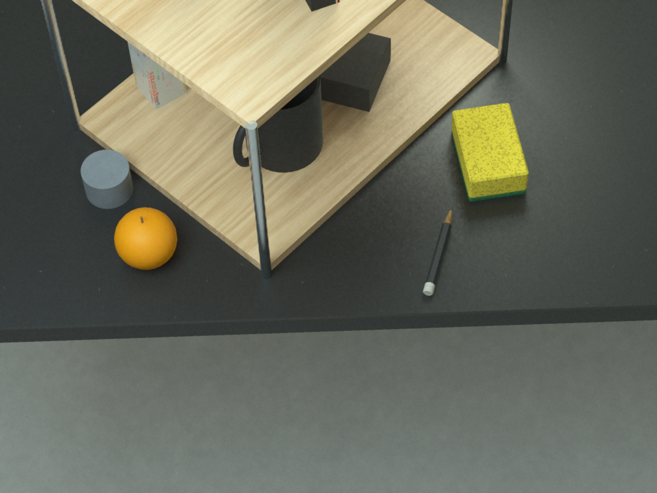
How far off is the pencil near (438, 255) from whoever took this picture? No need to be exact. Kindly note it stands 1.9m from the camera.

1.9m

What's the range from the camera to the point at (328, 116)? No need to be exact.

2m

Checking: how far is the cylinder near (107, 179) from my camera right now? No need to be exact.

1.9m

